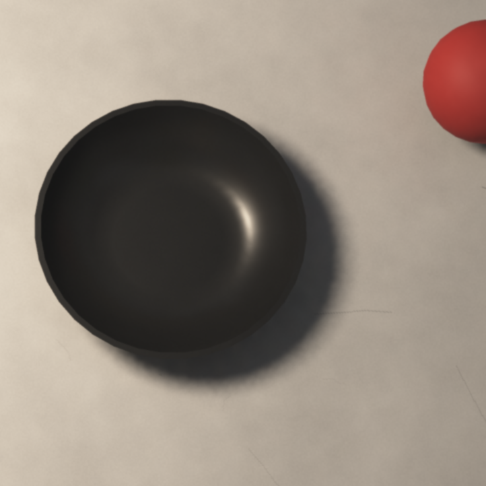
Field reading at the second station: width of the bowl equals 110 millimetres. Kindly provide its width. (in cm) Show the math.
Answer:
True span = 11.0 cm (your figure)
So the width is 11.0 cm.
